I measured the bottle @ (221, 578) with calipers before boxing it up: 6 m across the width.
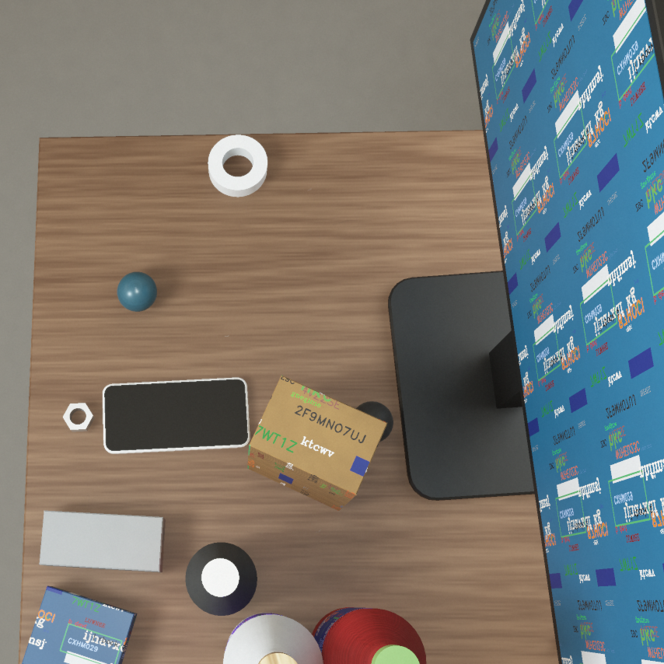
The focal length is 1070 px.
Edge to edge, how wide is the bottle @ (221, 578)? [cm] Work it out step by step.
6 m can't be right, so I'll go by the picture.
Distance from the camera ≈ 89.8 cm
Endpoints: (196, 553), (247, 604)
Size in the image = √((247 - 196)² + (604 - 553)²) = 72 px
True size = distance from the camera × size in the image / focal length = 89.8 × 72 / 1070 = 6.0 cm
